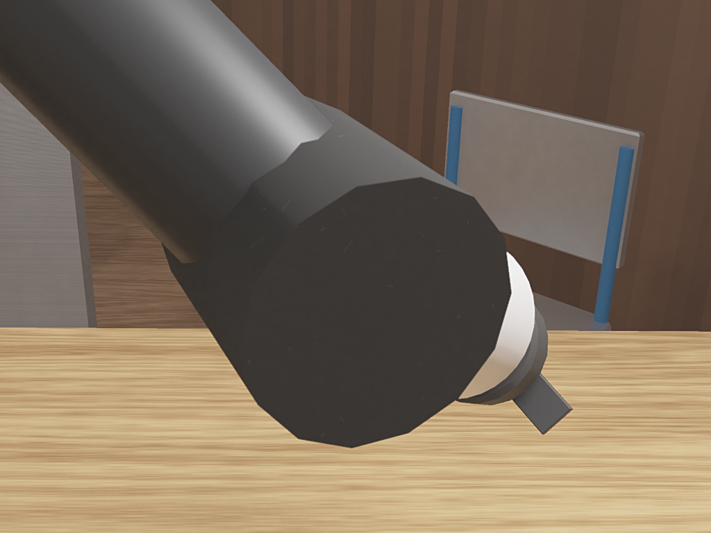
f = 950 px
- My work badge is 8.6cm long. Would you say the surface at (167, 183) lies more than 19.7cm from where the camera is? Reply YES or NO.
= YES
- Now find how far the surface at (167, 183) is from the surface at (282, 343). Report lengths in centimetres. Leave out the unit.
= 5.3
